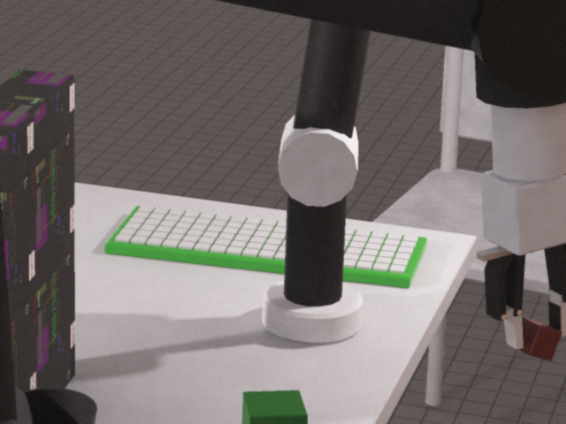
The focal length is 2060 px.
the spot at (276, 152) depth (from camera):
5.11 meters
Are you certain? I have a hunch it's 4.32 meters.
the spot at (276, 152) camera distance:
5.11 meters
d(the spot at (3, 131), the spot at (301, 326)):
0.48 meters
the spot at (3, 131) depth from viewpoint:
1.82 meters
